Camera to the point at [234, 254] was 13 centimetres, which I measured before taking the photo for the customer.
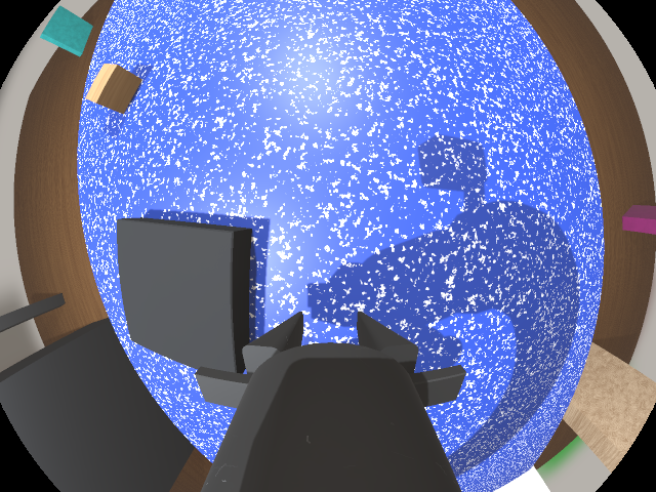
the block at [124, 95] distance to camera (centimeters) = 13.2
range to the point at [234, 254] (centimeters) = 13
